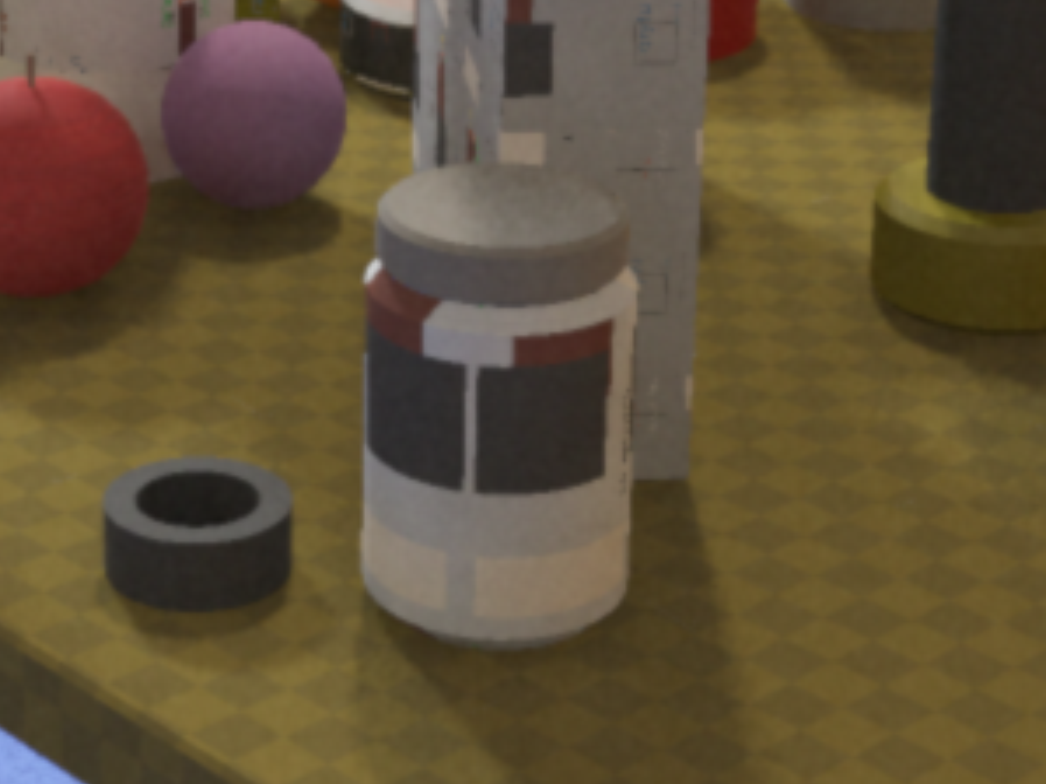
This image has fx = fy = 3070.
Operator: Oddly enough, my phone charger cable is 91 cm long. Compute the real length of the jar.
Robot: 11.7 cm.
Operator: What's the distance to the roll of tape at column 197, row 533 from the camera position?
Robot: 75.8 cm.
